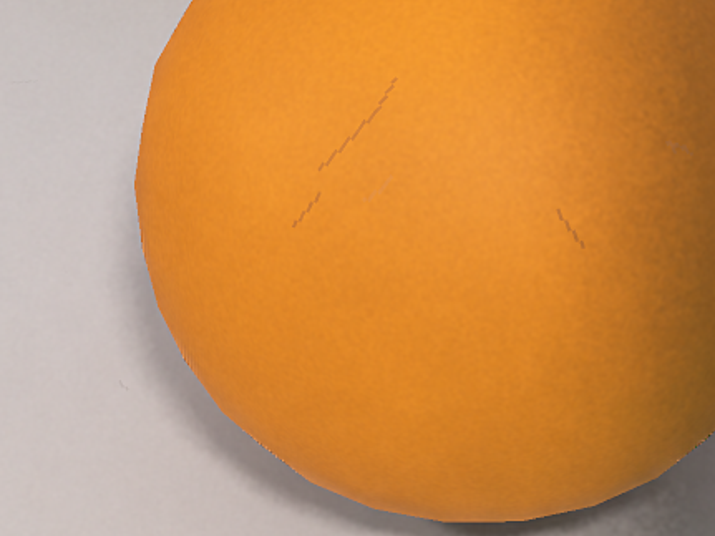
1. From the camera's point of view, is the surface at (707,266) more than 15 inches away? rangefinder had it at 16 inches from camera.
Yes.
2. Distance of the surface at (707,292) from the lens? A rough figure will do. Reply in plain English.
16 inches.
